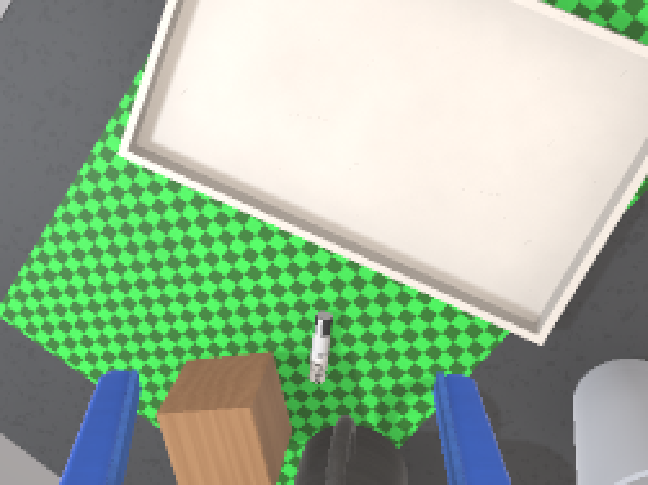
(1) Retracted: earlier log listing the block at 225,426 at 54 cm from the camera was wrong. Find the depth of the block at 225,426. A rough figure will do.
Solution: 43 cm
